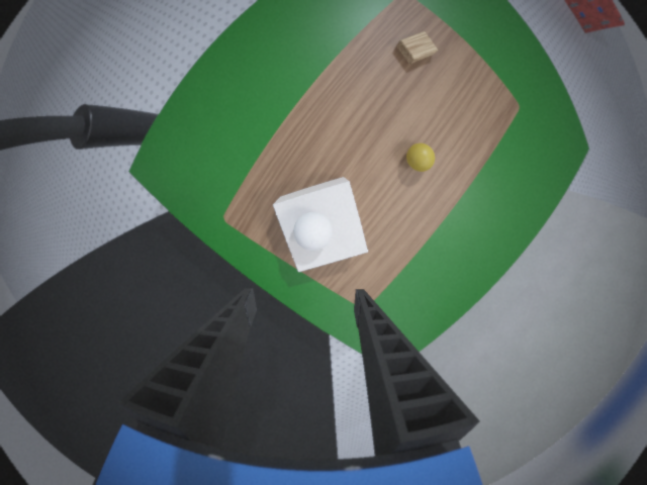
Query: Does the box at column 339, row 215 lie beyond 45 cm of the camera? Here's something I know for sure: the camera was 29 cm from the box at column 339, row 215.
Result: no
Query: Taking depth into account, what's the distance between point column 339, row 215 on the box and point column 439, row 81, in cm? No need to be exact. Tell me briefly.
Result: I get 27 cm.
